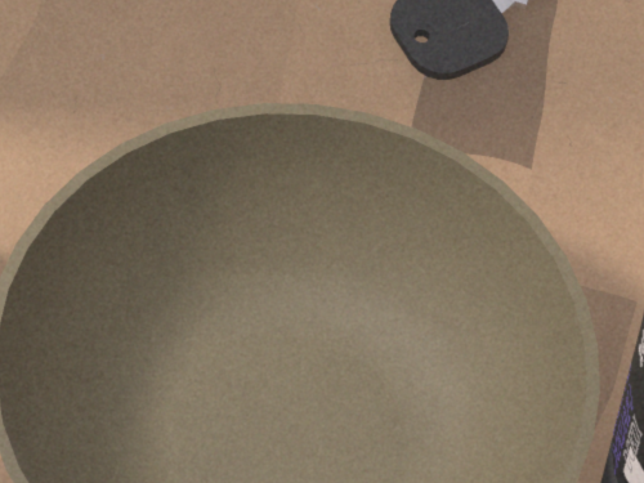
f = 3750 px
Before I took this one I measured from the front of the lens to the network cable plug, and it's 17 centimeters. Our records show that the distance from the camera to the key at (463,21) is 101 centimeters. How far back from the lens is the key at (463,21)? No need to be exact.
101 centimeters.

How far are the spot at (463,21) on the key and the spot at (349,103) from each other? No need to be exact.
4 centimeters.

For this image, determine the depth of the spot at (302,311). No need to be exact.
96 centimeters.

